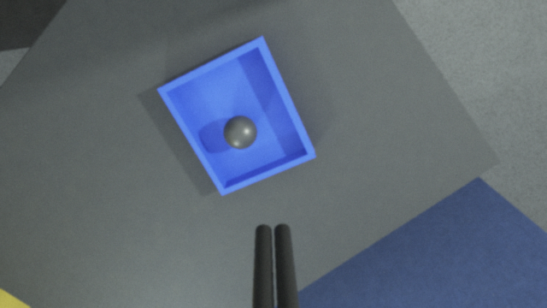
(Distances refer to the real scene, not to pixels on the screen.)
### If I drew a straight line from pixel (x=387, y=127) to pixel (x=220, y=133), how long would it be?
21.8 centimetres

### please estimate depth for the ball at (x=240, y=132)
38.5 centimetres

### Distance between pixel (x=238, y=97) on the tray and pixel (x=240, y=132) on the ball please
5.2 centimetres

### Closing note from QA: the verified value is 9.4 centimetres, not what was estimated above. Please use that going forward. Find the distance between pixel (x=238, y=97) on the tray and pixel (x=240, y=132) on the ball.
9.4 centimetres

